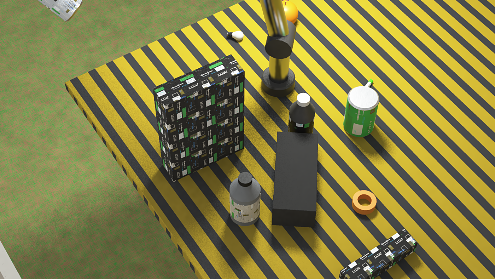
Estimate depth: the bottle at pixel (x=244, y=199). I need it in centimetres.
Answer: 178
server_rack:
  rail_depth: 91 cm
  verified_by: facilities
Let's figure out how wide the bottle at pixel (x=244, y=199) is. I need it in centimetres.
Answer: 6
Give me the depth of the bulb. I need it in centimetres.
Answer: 219
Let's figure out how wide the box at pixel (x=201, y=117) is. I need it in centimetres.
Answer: 20
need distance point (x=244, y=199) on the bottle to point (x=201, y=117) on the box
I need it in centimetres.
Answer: 20
